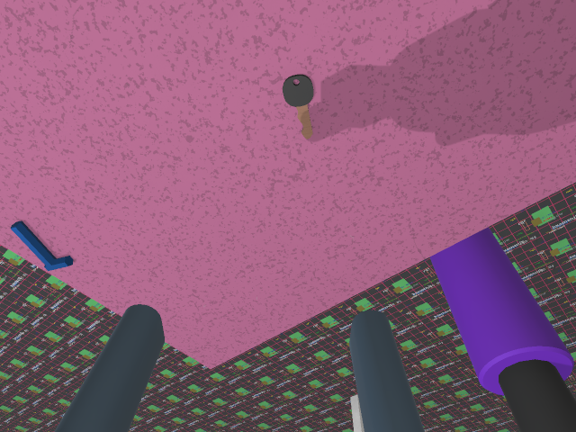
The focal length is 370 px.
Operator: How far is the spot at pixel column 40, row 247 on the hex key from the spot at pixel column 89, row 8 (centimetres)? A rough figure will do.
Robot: 20 cm
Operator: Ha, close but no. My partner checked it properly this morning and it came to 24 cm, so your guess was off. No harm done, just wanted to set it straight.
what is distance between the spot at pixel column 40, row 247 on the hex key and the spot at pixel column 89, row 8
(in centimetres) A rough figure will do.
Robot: 24 cm
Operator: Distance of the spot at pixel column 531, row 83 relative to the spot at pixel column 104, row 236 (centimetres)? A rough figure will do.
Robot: 39 cm
